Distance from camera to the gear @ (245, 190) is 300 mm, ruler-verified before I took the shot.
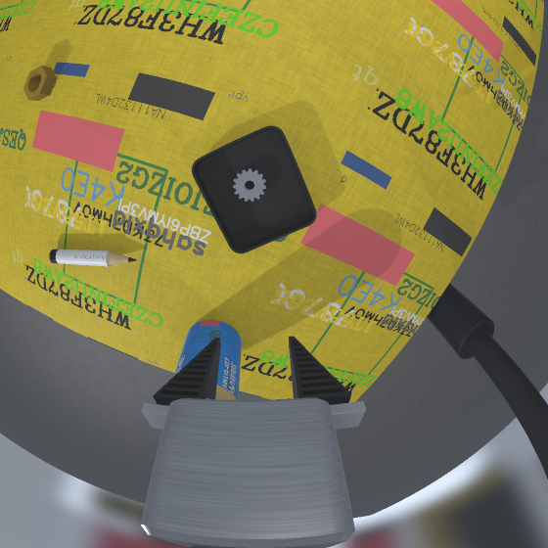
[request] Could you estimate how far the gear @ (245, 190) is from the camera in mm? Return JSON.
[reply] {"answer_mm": 300}
